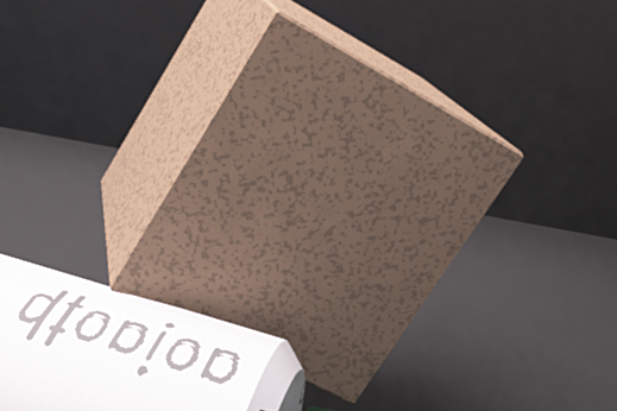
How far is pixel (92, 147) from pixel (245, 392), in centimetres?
30.7 cm.
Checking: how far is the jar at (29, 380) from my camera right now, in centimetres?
23.7 cm.
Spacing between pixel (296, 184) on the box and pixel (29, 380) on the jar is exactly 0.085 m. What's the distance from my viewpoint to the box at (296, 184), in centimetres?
26.7 cm.
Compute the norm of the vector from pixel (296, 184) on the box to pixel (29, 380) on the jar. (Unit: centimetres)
8.5 cm.
